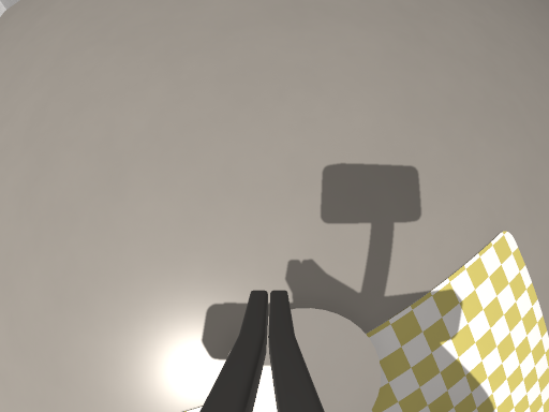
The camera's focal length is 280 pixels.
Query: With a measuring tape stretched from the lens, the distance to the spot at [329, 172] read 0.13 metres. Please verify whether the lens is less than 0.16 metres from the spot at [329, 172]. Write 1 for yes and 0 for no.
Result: 1
